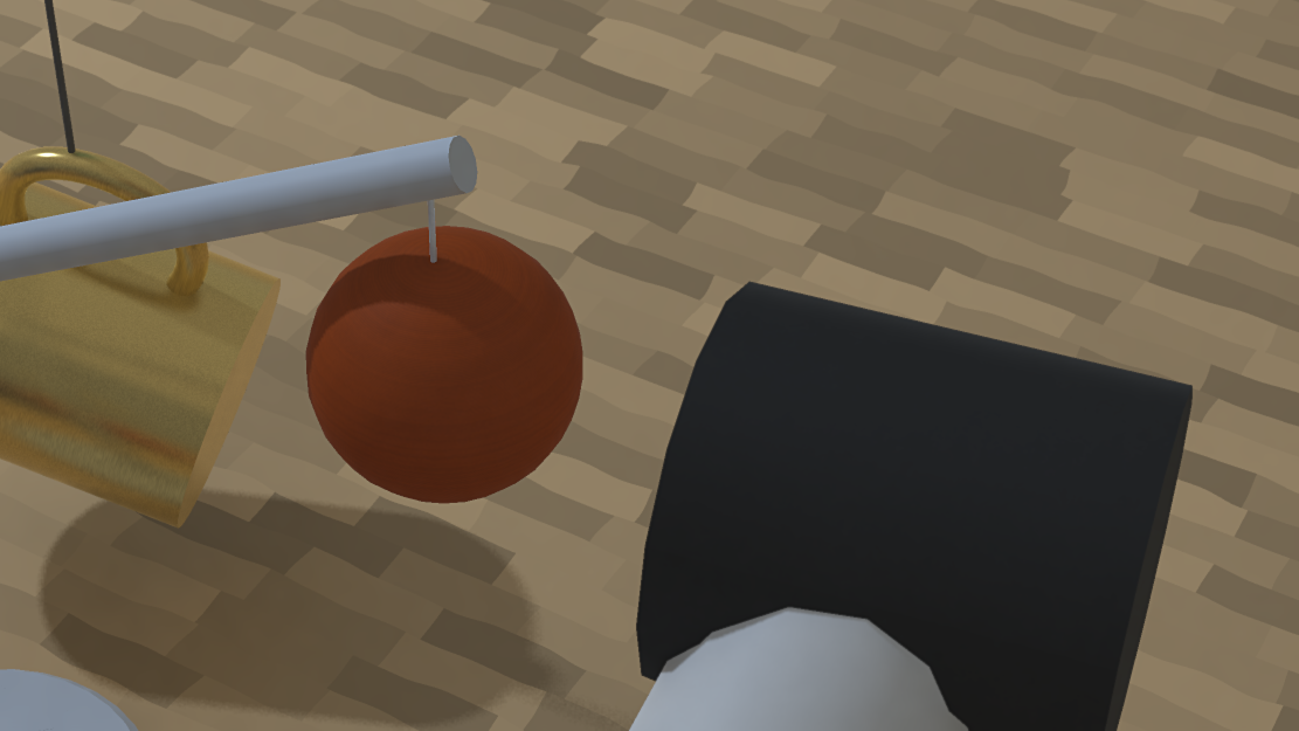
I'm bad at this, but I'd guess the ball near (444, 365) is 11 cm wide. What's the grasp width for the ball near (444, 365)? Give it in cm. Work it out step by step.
Distance ≈ 63.4 cm
Opposite edges: (346, 266), (542, 462)
Apparent size = sqrt((542 - 346)^2 + (462 - 266)^2) = 277 px
Focal length ≈ 2680 px
Physical size = distance * apparent size / focal length = 63.4 * 277 / 2680 = 6.6 cm
